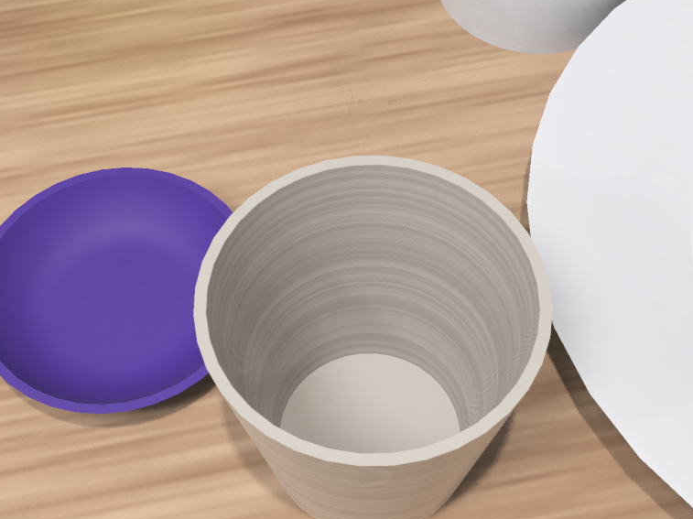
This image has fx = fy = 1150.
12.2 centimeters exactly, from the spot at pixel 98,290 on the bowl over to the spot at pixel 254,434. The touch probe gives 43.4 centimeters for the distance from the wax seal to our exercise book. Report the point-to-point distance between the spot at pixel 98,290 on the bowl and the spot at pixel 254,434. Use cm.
Straight-line distance, the spot at pixel 98,290 on the bowl to the spot at pixel 254,434: 12.2 centimeters.

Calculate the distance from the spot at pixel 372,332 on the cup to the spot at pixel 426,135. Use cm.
A string stretched from the spot at pixel 372,332 on the cup to the spot at pixel 426,135 would measure 9.1 centimeters.

